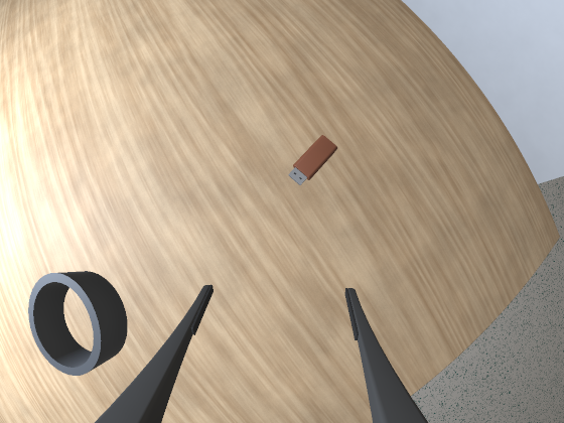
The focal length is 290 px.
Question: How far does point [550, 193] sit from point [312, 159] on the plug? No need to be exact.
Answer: ~1.81 m

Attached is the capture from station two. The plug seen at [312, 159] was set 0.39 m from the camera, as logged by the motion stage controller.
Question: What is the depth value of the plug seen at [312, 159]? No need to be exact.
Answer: 0.39 m

